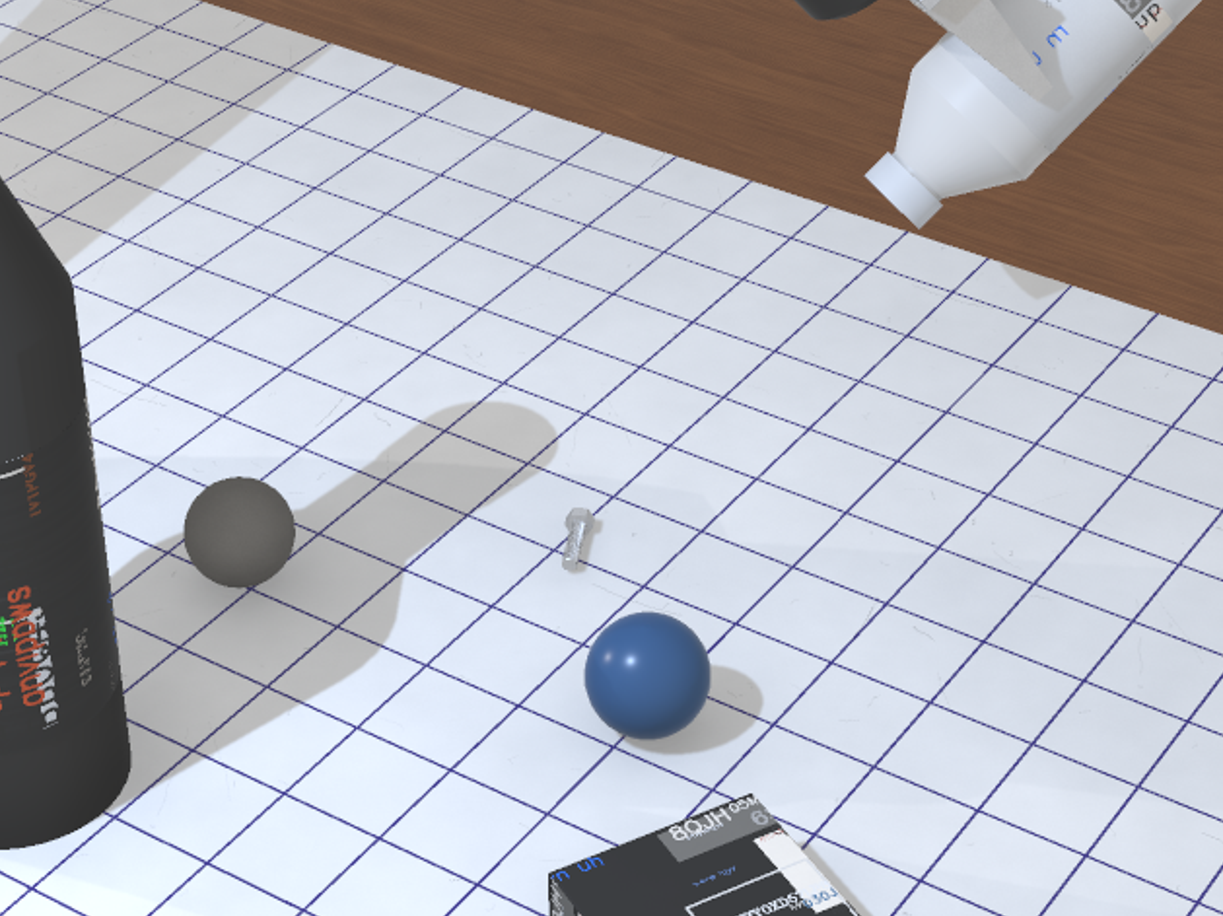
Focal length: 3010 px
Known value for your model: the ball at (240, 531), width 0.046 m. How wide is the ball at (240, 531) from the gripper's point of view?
0.046 m
